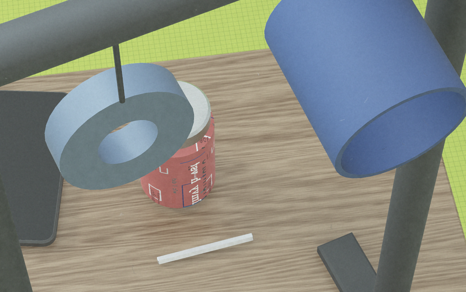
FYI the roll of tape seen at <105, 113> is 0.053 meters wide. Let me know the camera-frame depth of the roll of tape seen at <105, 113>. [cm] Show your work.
True size = 5.3 cm (given)
Opposite edges: (55, 162), (181, 89)
Size in the image = sqrt((181 - 55)^2 + (162 - 89)^2) = 146 px
Focal length ≈ 1340 px
Depth = focal length * true size / size in the image = 1340 * 5.3 / 146 = 48.6 cm
